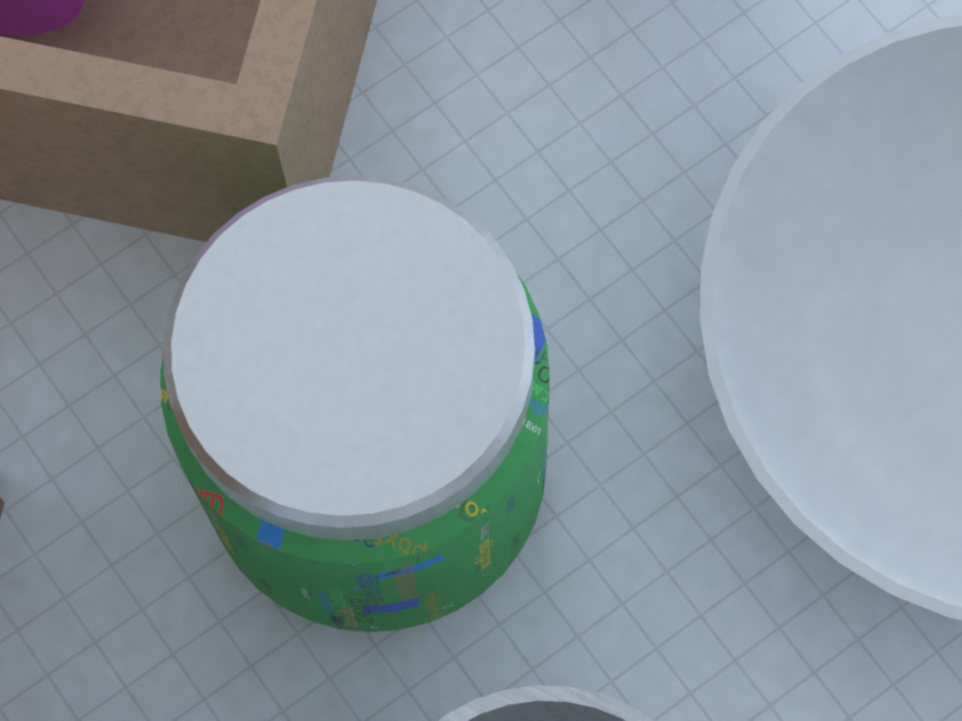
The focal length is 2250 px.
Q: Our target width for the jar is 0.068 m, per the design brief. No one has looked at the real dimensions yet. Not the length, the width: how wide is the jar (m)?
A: 0.082m
